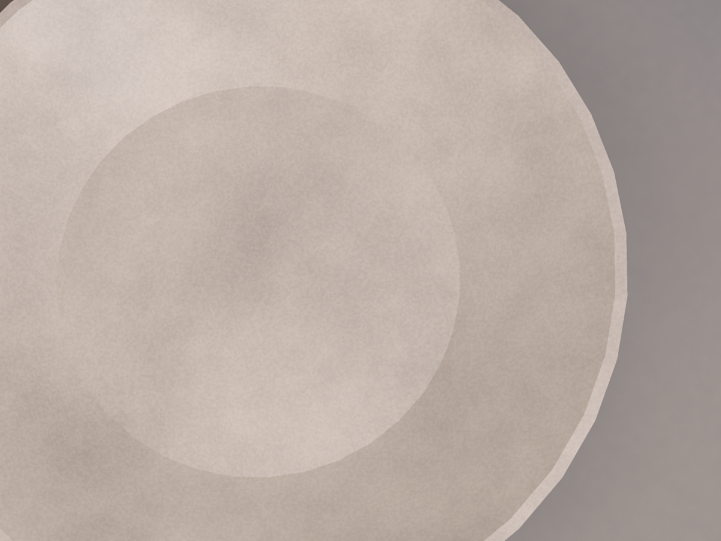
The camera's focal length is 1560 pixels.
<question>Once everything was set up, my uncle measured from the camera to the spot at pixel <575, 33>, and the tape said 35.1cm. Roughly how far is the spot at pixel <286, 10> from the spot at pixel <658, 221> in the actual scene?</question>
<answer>Straight line: 9.3cm.</answer>
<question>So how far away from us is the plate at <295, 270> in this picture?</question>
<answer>It's 33.3cm away.</answer>
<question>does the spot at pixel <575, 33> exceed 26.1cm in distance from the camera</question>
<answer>yes</answer>
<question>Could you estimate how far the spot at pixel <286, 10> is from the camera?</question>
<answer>The camera is 34cm from the spot at pixel <286, 10>.</answer>
